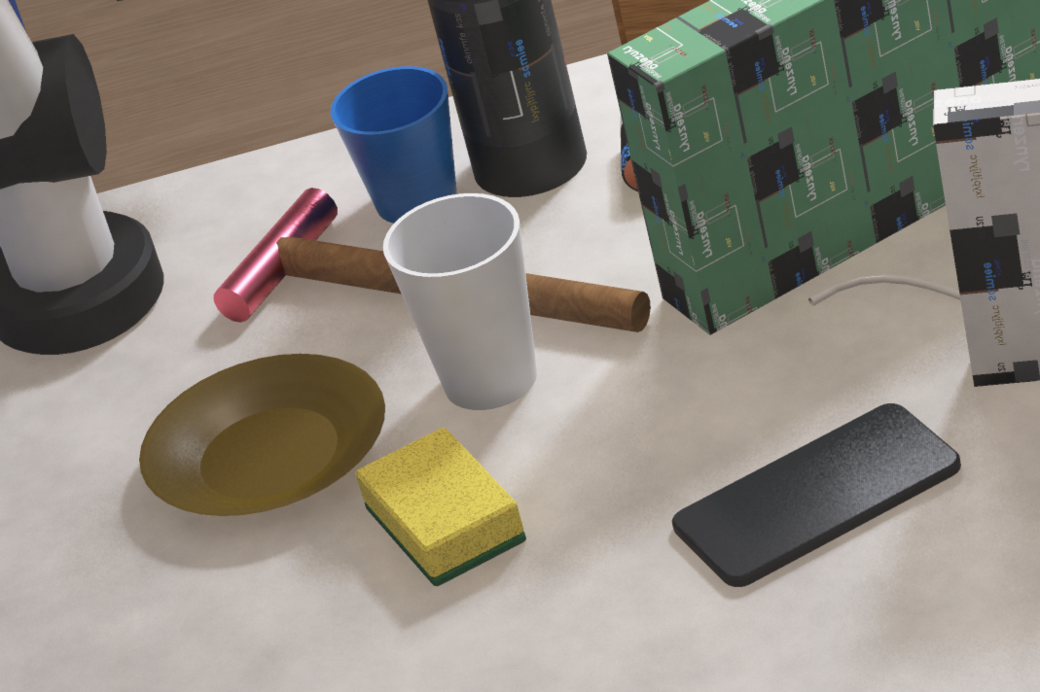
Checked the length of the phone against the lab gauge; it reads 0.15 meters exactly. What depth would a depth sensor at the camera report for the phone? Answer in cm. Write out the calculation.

Actual size ≈ 15.0 cm (from the question)
Edge pixels: (698, 556), (931, 431)
Size in pixels = √((931 − 698)² + (556 − 431)²) = 264 px
Focal length ≈ 3290 px
Distance from the camera = focal length × actual size ÷ size in pixels = 3290 × 15.0 ÷ 264 = 186.9 cm
